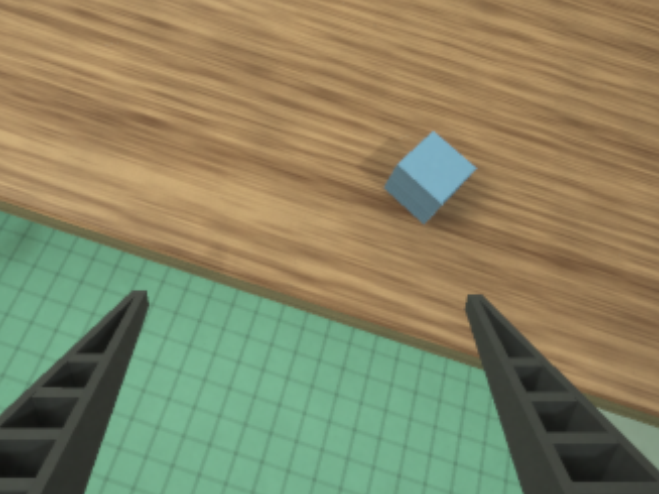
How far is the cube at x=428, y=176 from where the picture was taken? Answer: 27.2 centimetres
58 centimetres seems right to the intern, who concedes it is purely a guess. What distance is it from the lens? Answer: 27.2 centimetres
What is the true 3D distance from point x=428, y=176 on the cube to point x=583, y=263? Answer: 11.3 centimetres
